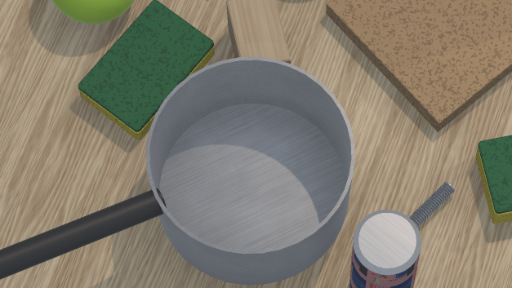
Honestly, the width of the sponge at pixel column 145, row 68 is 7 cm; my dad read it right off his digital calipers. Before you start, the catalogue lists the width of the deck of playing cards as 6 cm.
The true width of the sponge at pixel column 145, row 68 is 7 cm.
